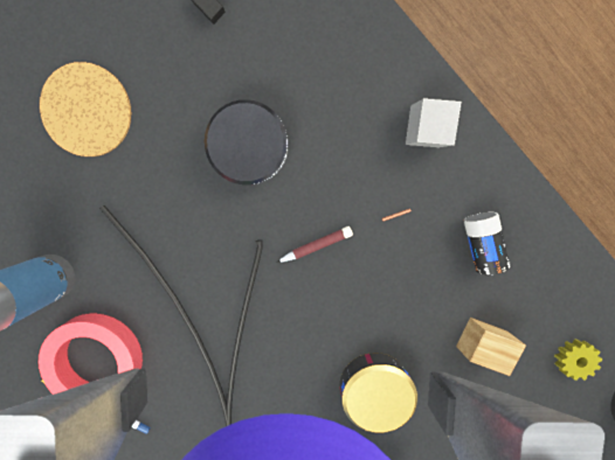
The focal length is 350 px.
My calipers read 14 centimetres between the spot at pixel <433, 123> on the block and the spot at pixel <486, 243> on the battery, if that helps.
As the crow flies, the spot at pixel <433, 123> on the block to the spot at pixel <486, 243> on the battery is 14 centimetres.
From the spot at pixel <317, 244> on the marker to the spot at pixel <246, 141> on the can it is 13.7 centimetres.
